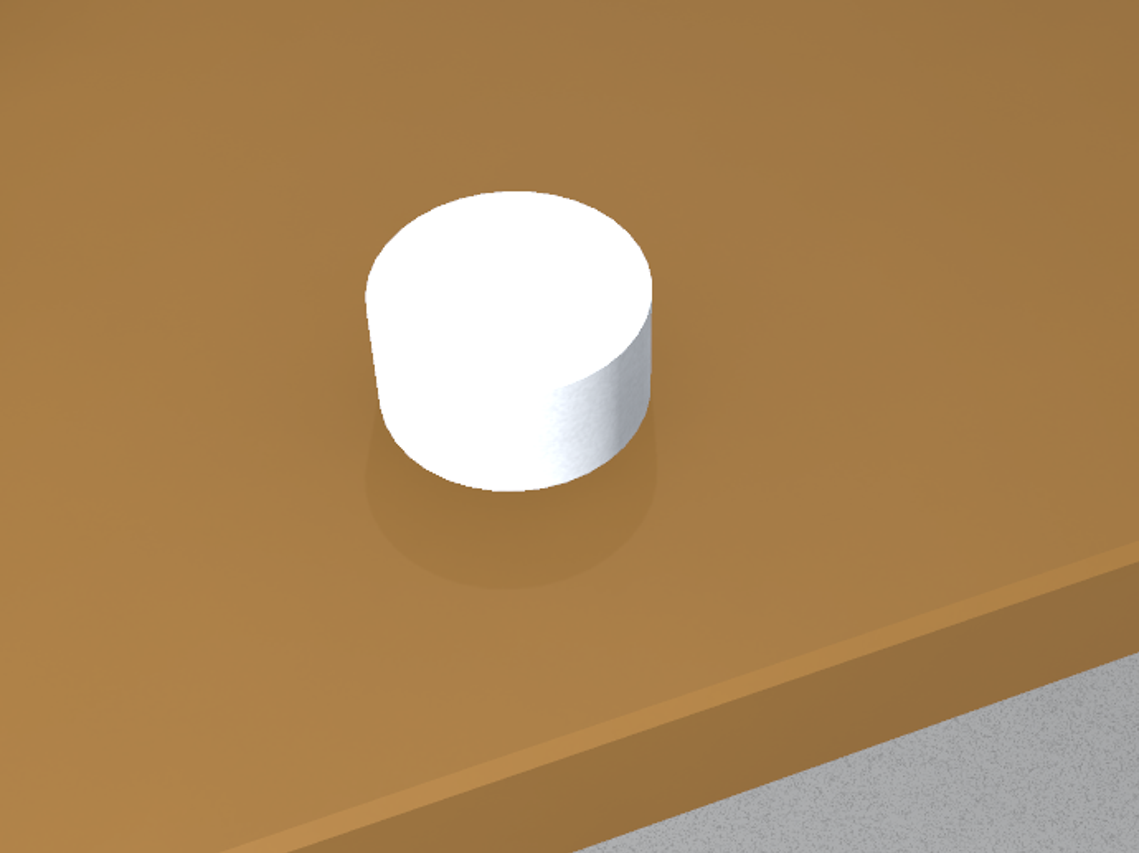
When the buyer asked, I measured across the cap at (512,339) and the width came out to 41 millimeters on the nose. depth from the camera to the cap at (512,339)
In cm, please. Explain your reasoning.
Actual span = 4.1 cm, as given
Opposite edges: (372, 341), (651, 341)
Apparent span = 651 - 372 = 279 px
Focal length: about 1890 px
Distance from the camera = focal length * actual span / apparent span = 1890 * 4.1 / 279 = 27.8 cm
